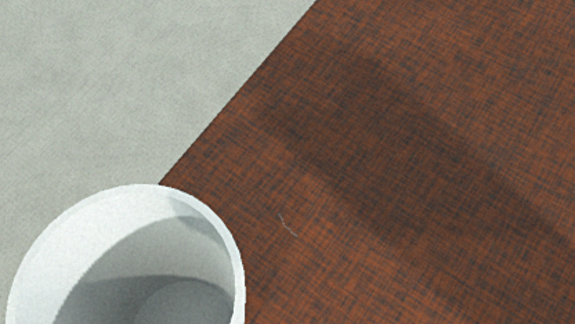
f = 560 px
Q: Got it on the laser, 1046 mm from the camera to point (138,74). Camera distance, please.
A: 1046 mm
